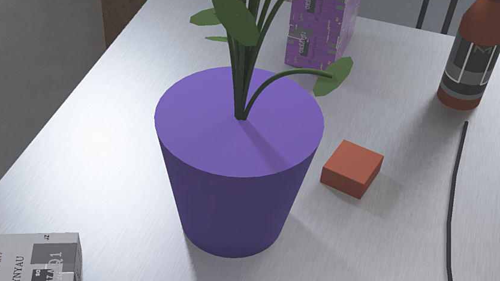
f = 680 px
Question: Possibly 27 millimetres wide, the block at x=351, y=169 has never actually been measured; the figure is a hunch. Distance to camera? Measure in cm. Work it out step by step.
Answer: Real span ≈ 4.8 cm
Endpoints: (329, 158), (374, 179)
Span in the image = √((374 - 329)² + (179 - 158)²) = 50 px
Distance from the camera = focal length × real span / span in the image = 680 × 4.8 / 50 = 65.3 cm
